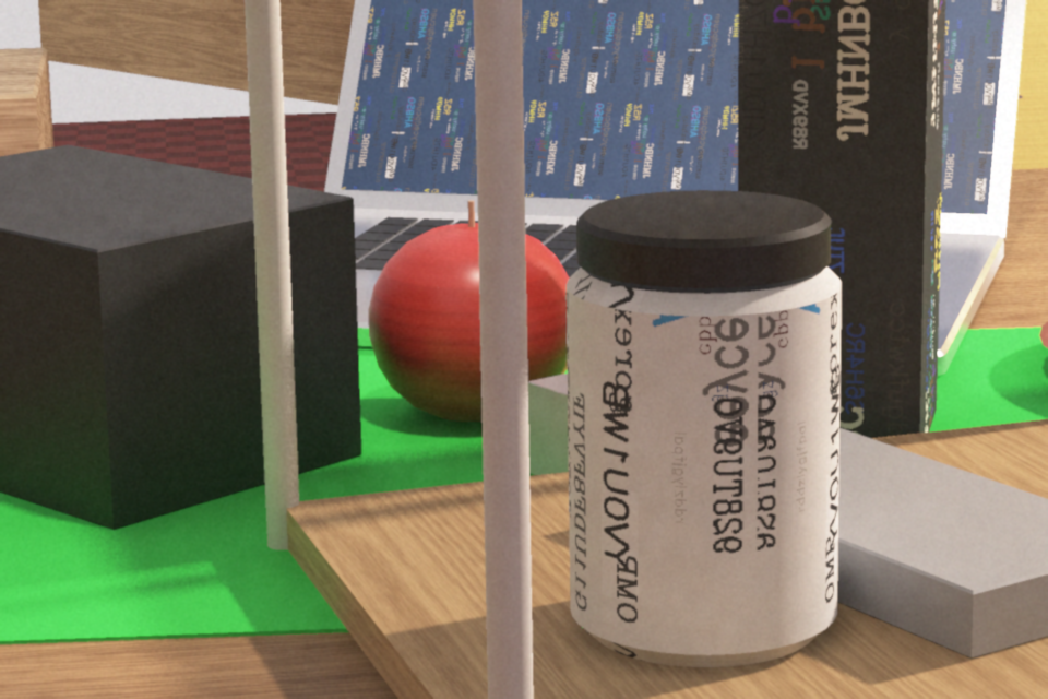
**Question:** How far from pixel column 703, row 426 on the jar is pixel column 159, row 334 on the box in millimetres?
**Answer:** About 265 mm

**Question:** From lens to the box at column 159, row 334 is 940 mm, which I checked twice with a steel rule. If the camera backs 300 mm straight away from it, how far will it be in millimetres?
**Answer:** 1240 mm

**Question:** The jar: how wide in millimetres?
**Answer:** About 76 mm

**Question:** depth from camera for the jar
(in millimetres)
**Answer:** About 743 mm

